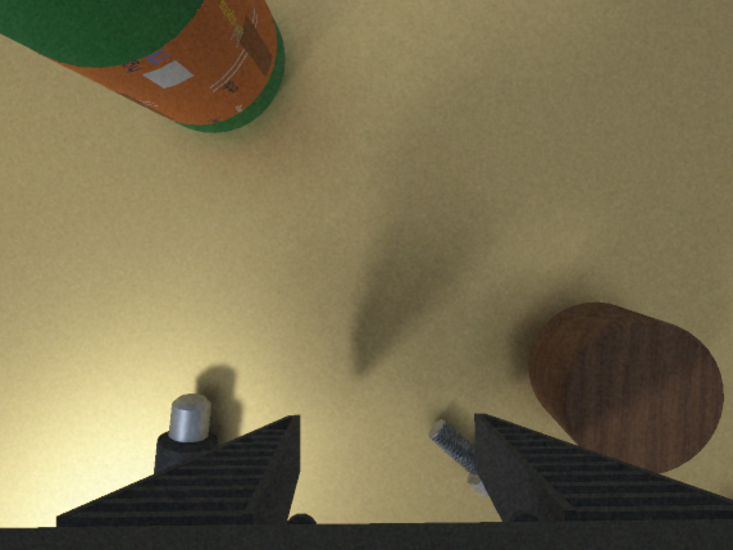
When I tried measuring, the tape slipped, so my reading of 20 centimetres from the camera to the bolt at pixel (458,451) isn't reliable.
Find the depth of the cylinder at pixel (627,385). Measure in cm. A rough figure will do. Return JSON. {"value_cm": 15}
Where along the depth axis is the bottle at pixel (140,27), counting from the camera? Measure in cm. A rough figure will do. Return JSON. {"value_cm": 9}
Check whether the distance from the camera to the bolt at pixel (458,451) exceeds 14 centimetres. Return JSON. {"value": true}
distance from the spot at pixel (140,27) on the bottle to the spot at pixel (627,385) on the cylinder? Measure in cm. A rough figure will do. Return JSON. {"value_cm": 14}
